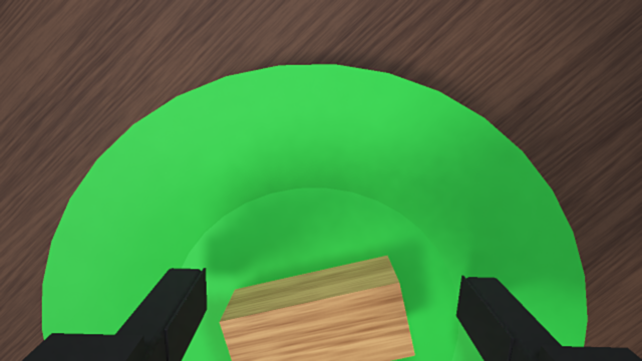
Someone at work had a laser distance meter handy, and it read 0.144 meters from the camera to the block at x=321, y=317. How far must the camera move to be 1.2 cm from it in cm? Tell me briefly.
It works out to 13.2 cm.
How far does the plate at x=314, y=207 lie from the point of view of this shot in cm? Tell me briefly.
The camera is 16.2 cm from the plate at x=314, y=207.
